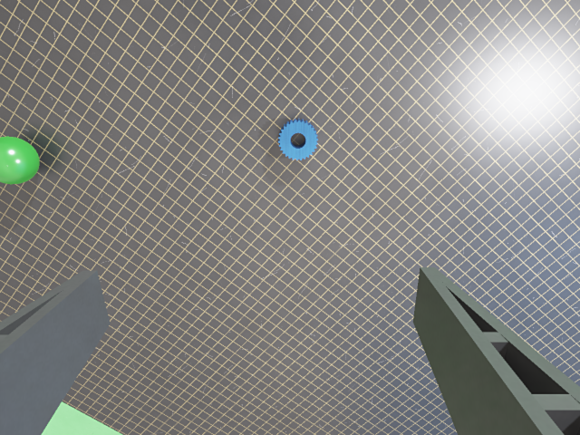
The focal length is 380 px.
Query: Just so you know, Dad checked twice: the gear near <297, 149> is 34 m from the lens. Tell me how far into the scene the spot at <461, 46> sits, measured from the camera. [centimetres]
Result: 33 cm.
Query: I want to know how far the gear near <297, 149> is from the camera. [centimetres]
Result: That 34 m doesn't fit this picture. I'd estimate 34 cm.
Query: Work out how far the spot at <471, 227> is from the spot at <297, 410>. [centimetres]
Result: 31 cm.
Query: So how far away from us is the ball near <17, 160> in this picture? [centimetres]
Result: 33 cm.
